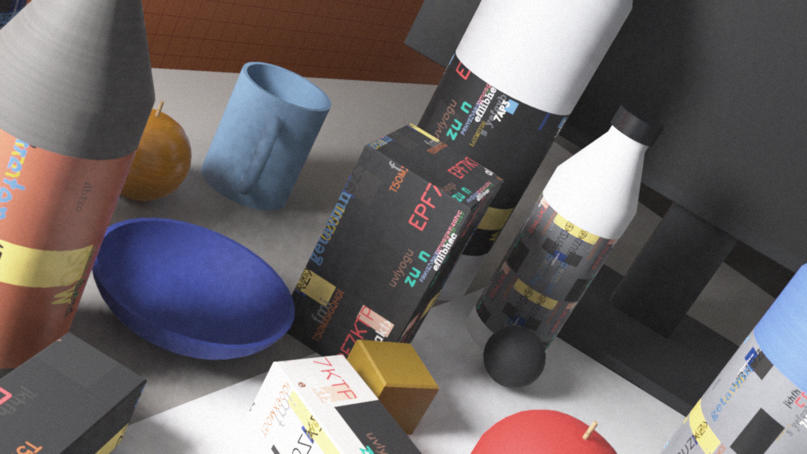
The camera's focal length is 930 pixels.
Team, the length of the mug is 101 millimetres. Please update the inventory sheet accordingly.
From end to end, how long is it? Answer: 101 millimetres
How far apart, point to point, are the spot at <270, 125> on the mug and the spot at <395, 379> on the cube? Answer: 196 millimetres
